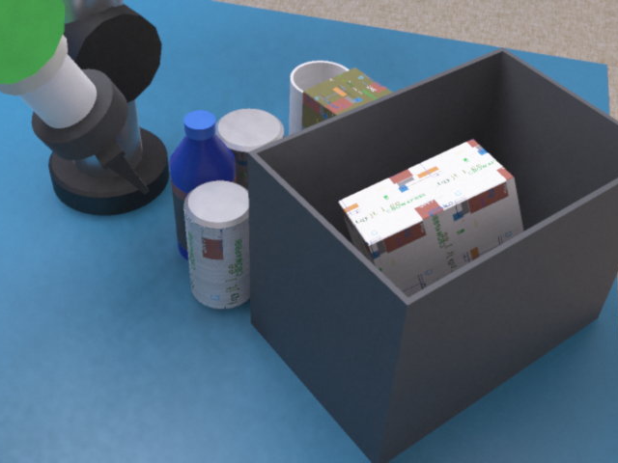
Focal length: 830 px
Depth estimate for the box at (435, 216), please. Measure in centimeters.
Its depth is about 65.7 centimetres.

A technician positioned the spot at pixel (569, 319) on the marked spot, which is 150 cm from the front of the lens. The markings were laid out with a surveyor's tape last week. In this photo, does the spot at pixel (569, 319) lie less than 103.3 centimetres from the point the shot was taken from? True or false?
false

